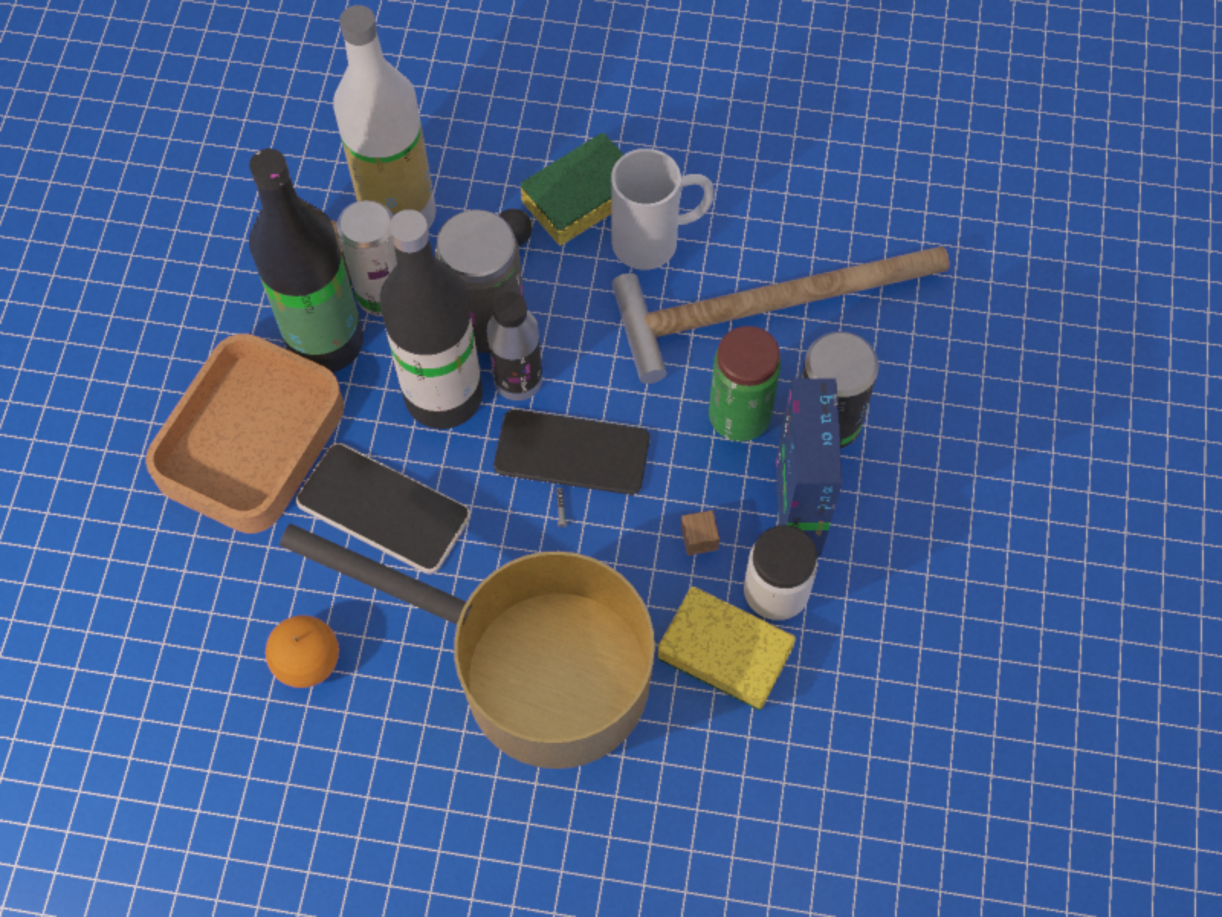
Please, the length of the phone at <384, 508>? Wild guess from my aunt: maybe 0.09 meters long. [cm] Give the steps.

Depth ≈ 158.7 cm
Endpoints: (313, 472), (454, 543)
Span in pixels = sqrt((454 - 313)^2 + (543 - 472)^2) = 158 px
Focal length ≈ 1700 px
True span = depth * span in pixels / focal length = 158.7 * 158 / 1700 = 14.7 cm
